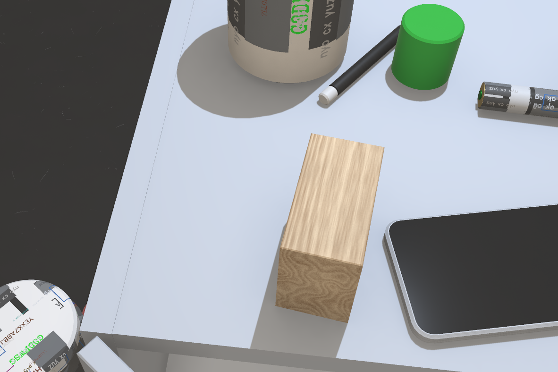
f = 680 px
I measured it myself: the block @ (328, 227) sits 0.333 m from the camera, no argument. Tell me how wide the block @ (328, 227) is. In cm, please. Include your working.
Distance = 33.3 cm, as given
Opposite edges: (287, 219), (368, 235)
Size in the image = √((368 - 287)² + (235 - 219)²) = 83 px
Actual size = distance × size in the image / focal length = 33.3 × 83 / 680 = 4.1 cm
